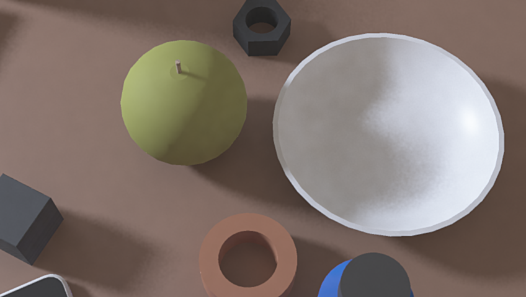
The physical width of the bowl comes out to 13 cm.
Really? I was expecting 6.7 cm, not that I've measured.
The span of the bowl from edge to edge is 13 cm.
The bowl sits 46.5 cm from the camera.
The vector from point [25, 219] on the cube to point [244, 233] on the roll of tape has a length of 11.7 cm.
